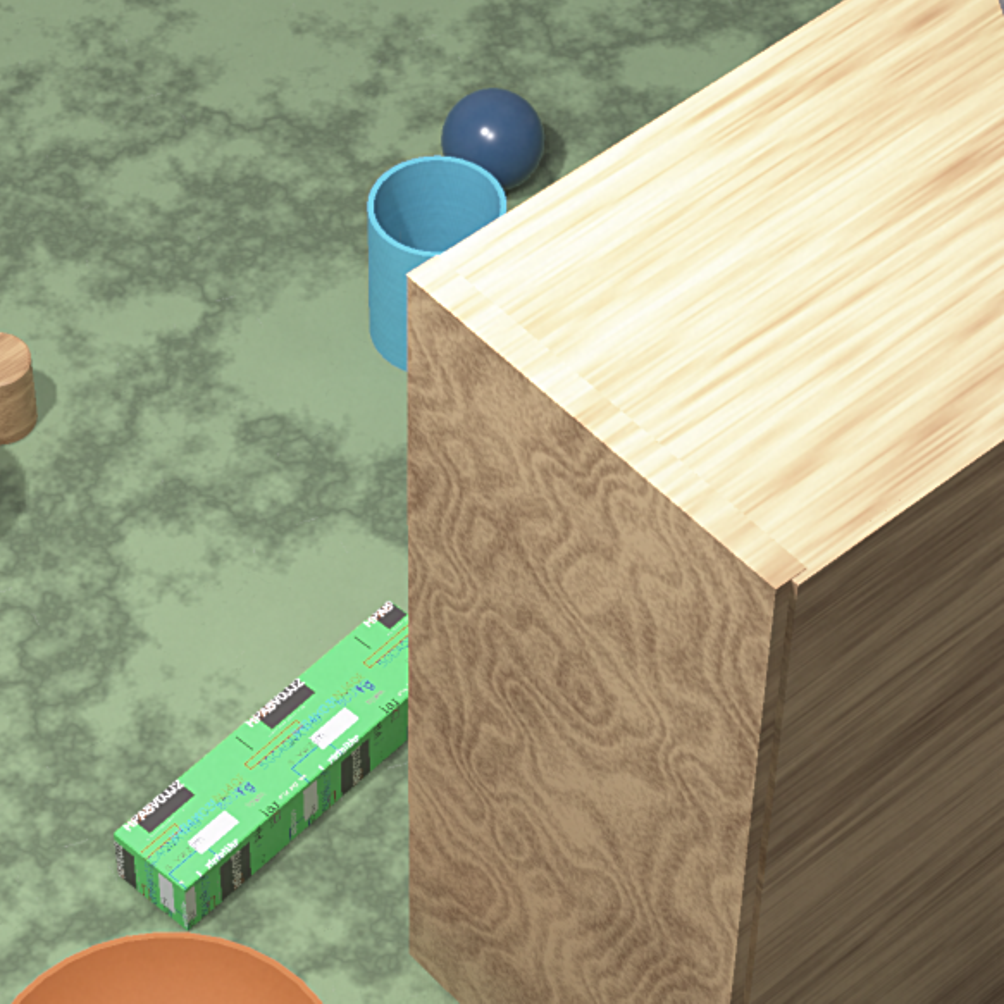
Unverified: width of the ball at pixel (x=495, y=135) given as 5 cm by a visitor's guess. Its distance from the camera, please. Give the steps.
Real span ~ 5.4 cm
Edges: (452, 109), (539, 158)
Span in the image = sqrt((539 - 452)**2 + (158 - 109)**2) = 100 px
Focal length ~ 4020 px
Distance = focal length * real span / span in the image = 4020 * 5.4 / 100 = 217.1 cm
